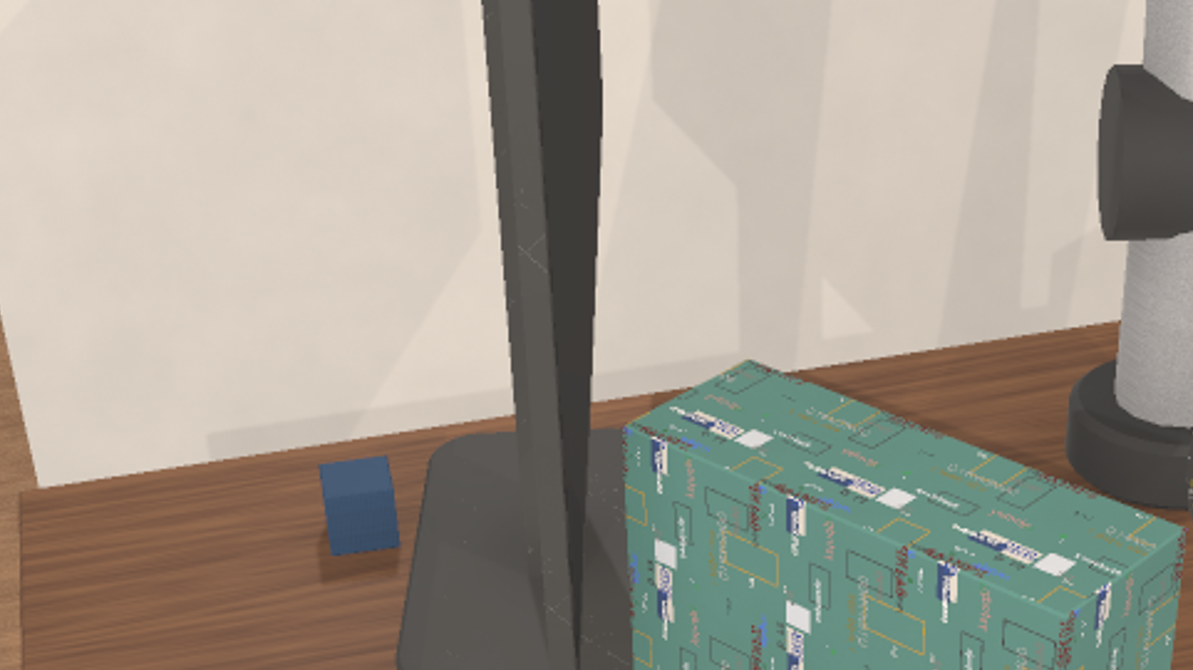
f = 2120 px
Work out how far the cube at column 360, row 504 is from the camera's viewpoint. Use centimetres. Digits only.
98

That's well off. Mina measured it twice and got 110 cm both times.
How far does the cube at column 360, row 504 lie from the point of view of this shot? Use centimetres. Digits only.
110

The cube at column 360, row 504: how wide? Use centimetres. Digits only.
4

